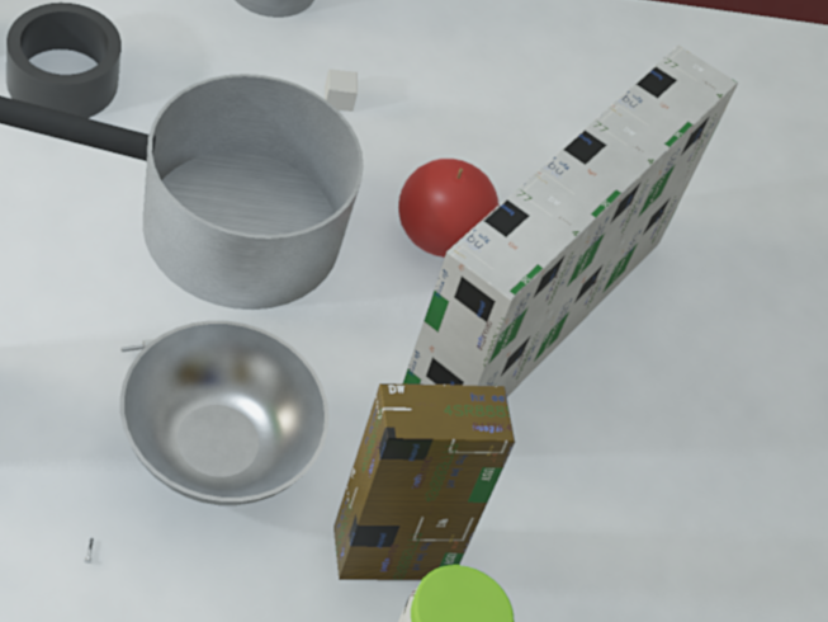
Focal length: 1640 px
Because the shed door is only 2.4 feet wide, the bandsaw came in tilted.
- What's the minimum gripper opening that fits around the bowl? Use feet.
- About 0.5 feet across.
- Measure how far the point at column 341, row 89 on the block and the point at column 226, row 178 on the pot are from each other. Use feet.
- About 0.5 feet.
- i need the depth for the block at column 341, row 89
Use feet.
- Depth: 4.7 feet.
